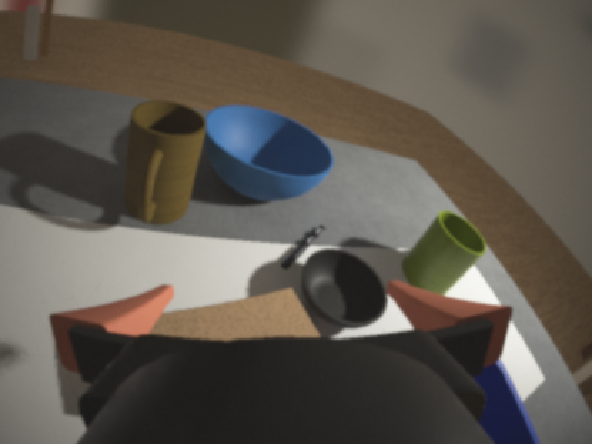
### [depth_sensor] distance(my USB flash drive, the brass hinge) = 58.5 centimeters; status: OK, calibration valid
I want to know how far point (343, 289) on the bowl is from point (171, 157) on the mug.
20.4 centimeters

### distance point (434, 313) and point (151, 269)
22.1 centimeters

